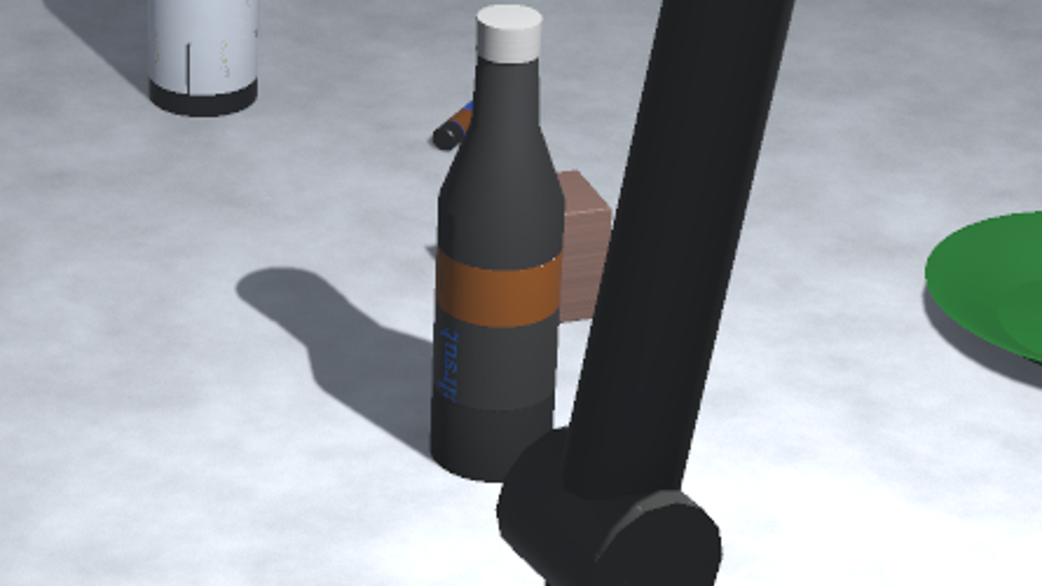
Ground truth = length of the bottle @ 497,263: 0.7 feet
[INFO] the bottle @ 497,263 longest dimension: 0.7 feet
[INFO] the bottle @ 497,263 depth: 4.2 feet
